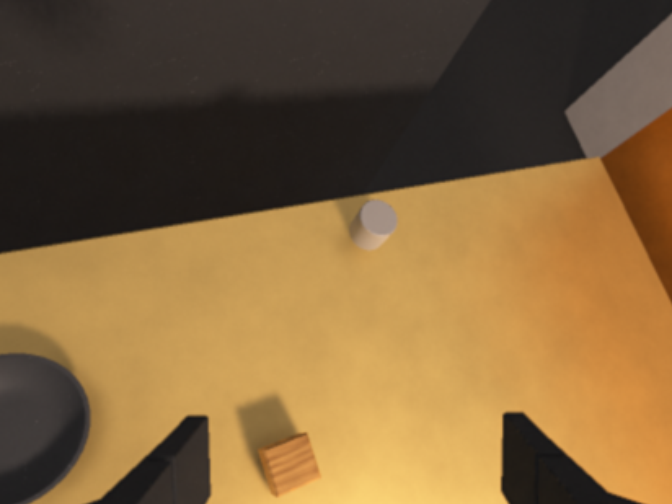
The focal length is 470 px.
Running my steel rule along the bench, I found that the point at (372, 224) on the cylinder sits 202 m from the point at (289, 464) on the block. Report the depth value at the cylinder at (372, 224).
That's 404 mm.

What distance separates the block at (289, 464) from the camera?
About 316 mm from the camera.

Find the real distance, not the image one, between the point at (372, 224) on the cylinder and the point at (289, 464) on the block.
About 202 mm, going by the photo. Is 202 m a typo?

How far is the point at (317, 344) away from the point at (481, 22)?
~2080 mm

